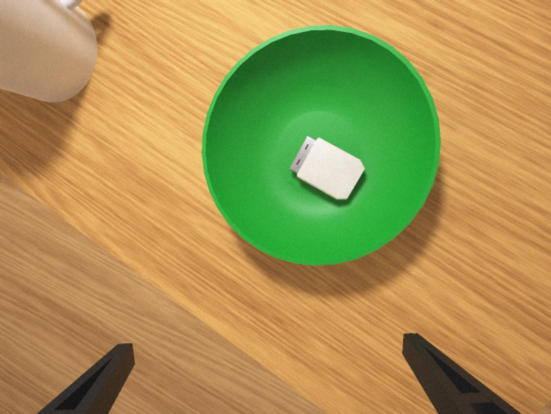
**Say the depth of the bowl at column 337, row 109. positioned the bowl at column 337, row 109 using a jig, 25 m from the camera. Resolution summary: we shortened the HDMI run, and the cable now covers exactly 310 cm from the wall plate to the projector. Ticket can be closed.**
Roughly 25 cm. The 25 m figure must have the wrong number or unit.

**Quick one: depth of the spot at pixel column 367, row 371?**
26.1 cm

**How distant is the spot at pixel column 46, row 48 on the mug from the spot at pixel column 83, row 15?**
5.9 cm

